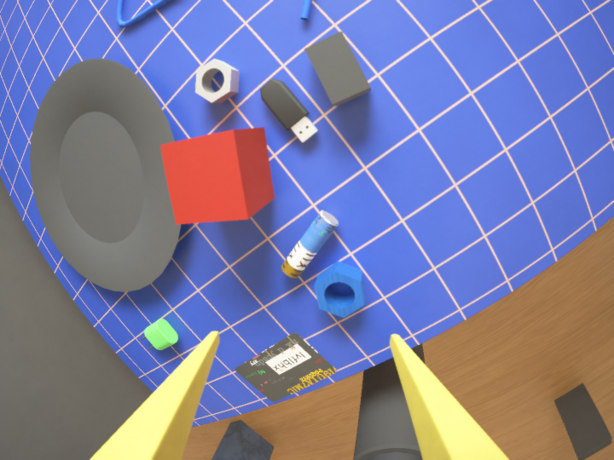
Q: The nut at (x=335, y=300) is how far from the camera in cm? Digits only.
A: 22.4
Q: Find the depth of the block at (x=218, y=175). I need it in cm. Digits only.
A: 16.6
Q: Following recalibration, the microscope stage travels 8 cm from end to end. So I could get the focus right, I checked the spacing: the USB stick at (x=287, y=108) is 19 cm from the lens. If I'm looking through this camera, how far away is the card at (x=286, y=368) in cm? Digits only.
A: 27.1
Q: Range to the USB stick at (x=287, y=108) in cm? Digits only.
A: 19
